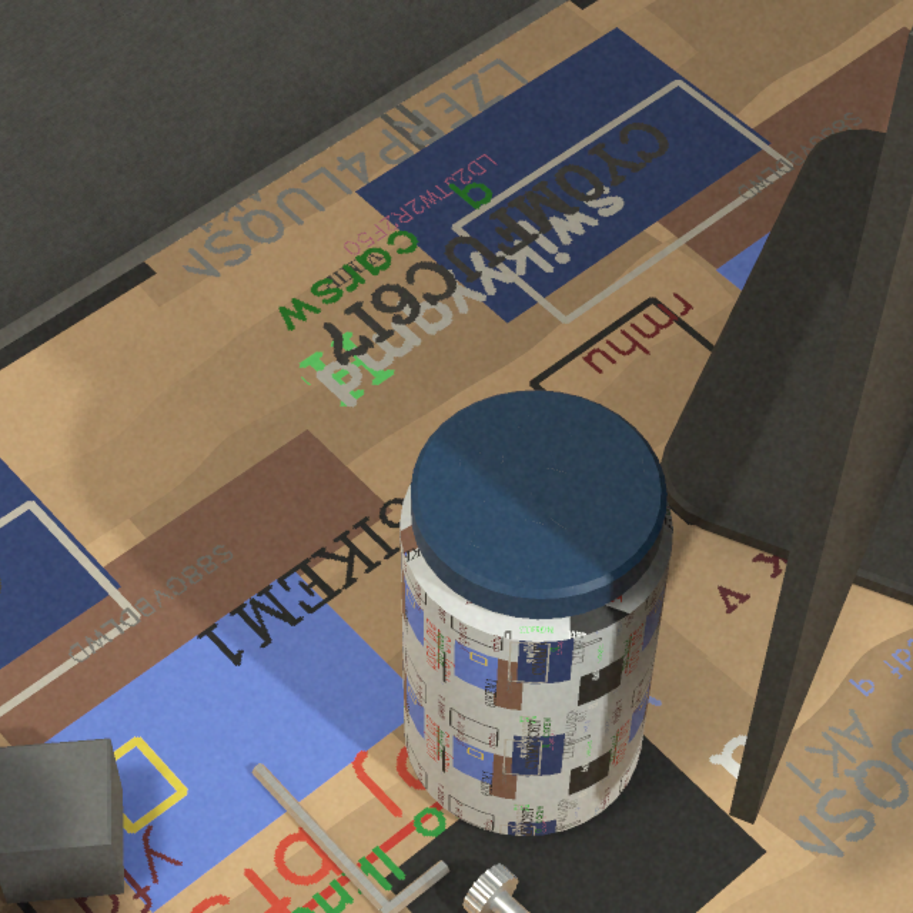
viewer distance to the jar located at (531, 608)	25.5in
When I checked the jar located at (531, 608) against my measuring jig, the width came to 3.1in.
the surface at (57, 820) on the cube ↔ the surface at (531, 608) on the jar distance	7.2in
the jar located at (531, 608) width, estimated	3.1in
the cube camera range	28.2in
